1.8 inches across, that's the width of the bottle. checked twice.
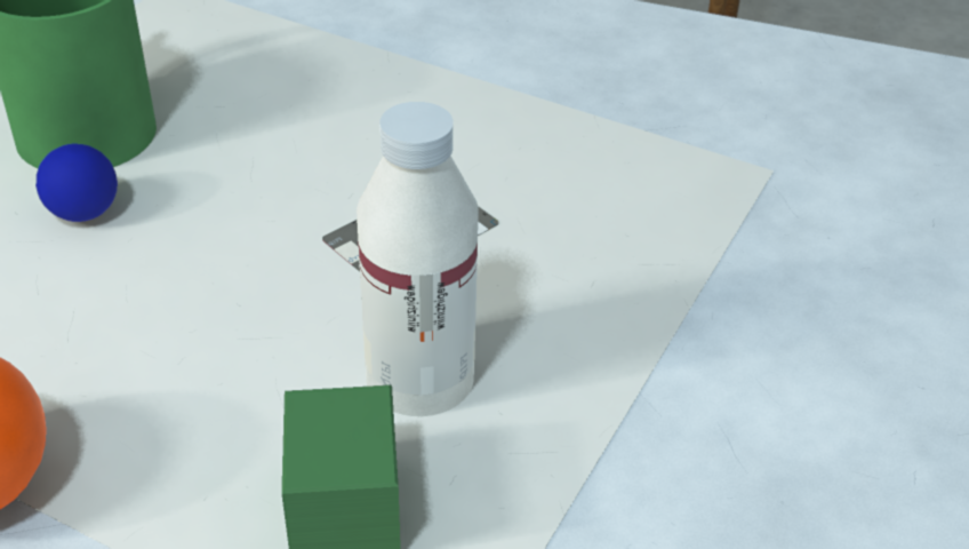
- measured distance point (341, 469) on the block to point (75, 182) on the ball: 9.2 inches.
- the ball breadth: 1.5 inches.
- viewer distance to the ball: 23 inches.
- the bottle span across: 1.8 inches.
